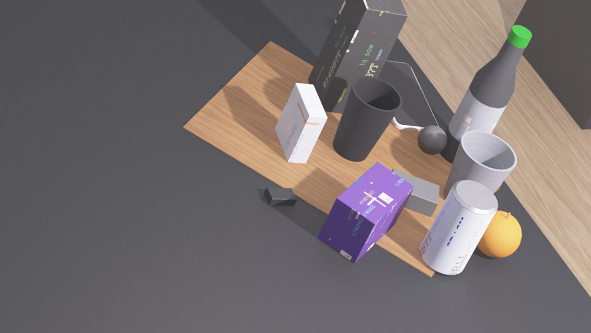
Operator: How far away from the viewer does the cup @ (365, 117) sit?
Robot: Somewhere near 2.78 metres.
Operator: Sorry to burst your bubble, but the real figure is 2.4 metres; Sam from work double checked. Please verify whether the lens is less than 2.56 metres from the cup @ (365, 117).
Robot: yes
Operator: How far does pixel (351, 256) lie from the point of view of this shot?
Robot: Depth: 2.3 metres.
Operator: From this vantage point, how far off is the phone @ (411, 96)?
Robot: It's 2.59 metres away.
